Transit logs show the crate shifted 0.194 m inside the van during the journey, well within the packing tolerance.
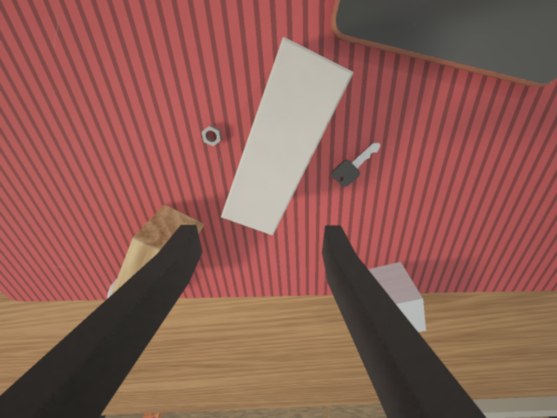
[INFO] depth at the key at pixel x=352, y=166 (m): 0.191
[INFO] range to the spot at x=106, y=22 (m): 0.152
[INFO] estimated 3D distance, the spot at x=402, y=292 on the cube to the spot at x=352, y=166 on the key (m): 0.122
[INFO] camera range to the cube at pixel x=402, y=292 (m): 0.213
